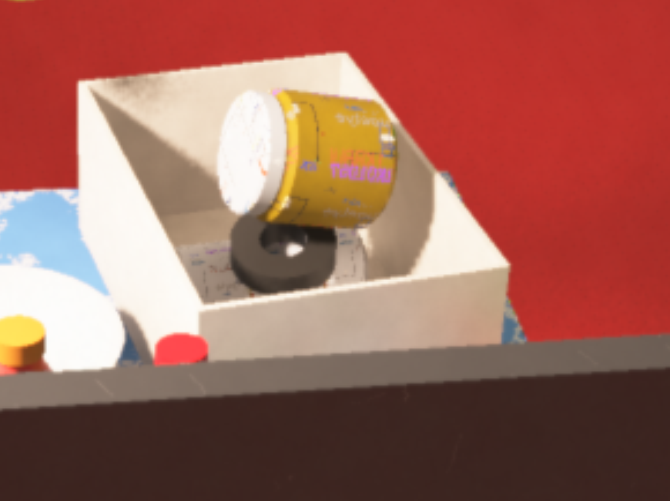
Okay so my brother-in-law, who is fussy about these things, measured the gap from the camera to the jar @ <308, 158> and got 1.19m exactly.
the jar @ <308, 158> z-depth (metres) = 1.19
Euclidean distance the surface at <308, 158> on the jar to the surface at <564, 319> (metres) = 1.54
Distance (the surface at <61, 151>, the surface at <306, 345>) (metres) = 1.89
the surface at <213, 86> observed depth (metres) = 1.35
